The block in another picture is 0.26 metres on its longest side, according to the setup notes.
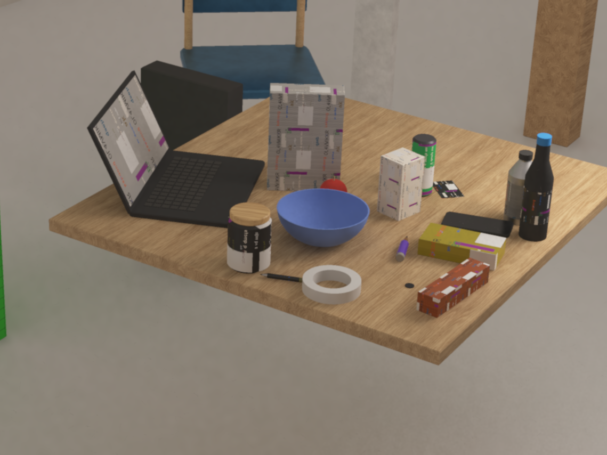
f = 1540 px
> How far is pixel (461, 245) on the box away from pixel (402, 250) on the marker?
0.12 metres
